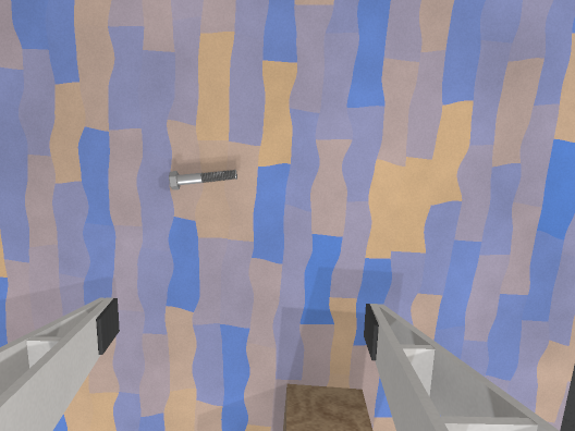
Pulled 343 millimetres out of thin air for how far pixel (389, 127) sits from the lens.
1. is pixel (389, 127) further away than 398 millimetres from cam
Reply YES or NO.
NO
